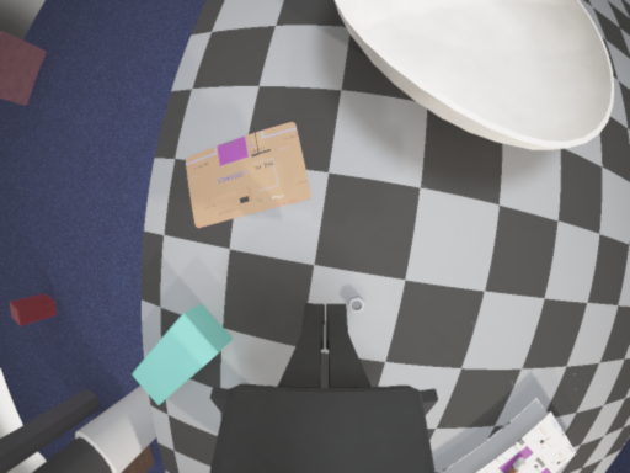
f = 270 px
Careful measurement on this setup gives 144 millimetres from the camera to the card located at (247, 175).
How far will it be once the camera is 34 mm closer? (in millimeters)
110
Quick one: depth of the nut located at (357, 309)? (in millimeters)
137
